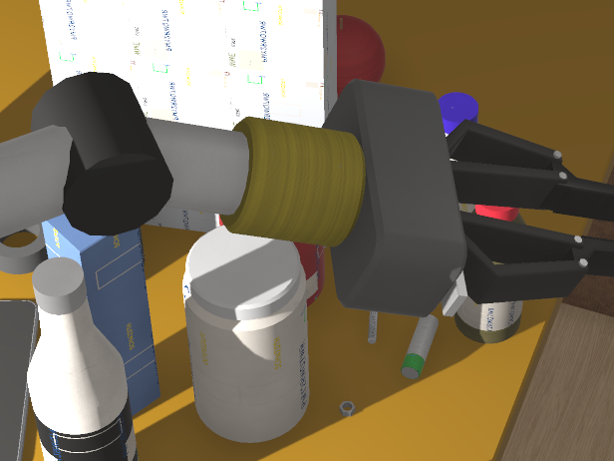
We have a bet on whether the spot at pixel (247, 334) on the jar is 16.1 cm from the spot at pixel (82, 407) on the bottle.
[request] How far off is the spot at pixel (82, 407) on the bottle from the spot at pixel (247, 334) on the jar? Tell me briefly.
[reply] 11.9 cm or so.
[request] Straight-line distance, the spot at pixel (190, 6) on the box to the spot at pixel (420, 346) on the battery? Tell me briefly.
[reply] Roughly 29.1 cm.
